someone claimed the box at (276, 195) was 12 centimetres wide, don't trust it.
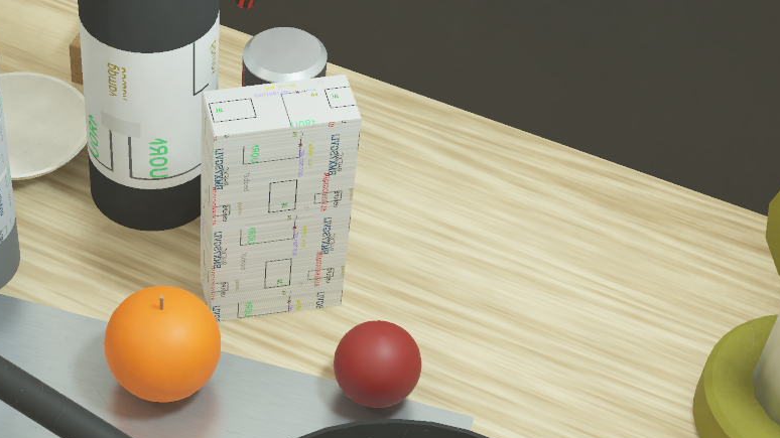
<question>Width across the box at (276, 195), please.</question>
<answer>roughly 9.1 centimetres</answer>
